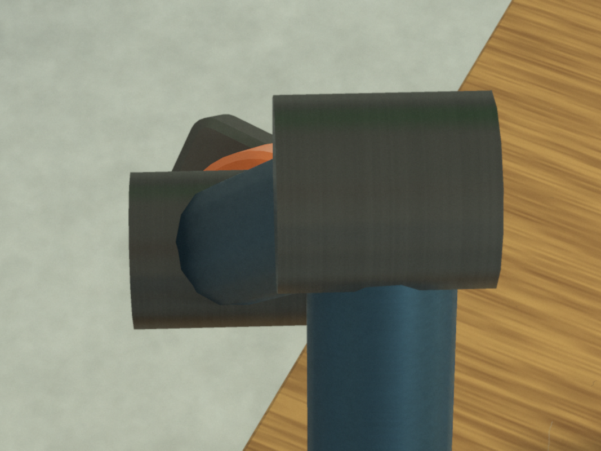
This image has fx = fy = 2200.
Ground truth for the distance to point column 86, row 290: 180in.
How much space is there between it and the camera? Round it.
180in.
